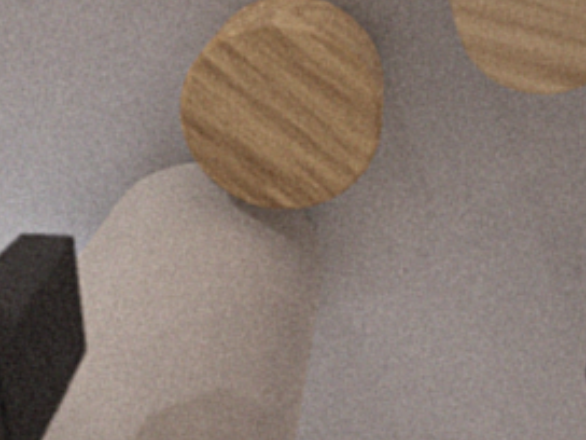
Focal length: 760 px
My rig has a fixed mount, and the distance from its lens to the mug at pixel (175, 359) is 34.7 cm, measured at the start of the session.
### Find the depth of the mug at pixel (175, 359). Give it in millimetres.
The mug at pixel (175, 359) is at a depth of 347 mm.

